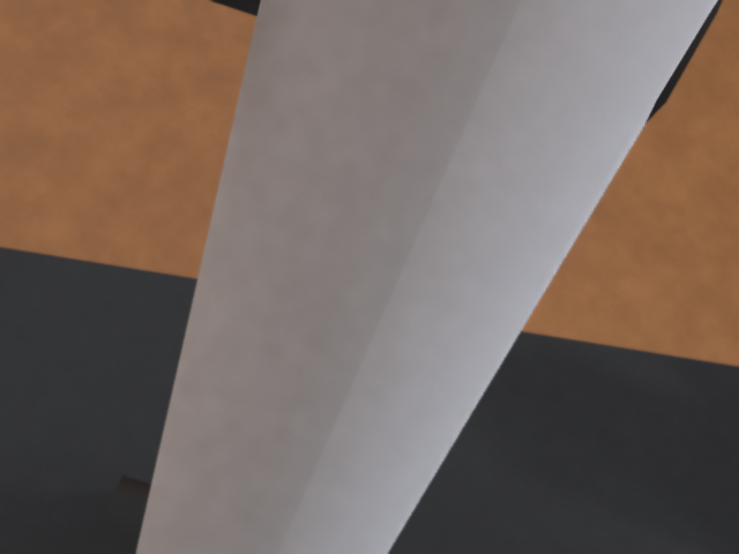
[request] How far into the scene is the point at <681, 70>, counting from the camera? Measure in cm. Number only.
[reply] 26.4
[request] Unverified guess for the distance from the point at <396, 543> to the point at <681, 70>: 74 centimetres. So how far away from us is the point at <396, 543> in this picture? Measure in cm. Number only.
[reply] 70.4
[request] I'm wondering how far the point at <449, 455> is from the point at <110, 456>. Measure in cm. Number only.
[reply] 16.5
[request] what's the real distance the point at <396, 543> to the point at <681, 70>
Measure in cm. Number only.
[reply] 47.1
